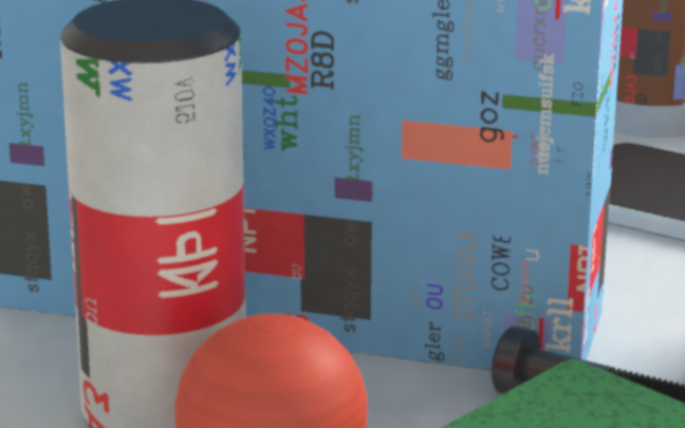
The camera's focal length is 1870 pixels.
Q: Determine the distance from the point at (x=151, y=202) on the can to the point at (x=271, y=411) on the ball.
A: ~72 mm.
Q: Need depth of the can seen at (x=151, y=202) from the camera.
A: ~546 mm.
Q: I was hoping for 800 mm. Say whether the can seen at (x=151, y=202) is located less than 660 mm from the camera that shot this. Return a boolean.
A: True
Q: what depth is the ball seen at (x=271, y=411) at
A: ~523 mm.
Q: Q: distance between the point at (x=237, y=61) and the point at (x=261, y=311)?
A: ~125 mm.
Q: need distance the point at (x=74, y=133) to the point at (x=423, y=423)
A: ~148 mm.
